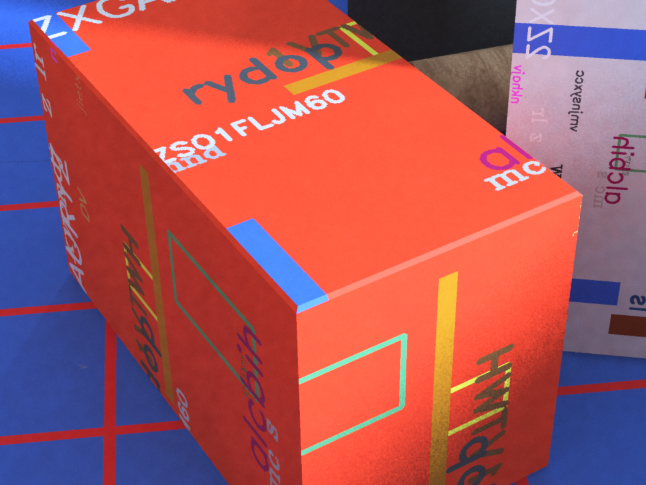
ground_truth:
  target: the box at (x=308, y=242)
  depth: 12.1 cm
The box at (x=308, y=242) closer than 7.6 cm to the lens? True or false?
false

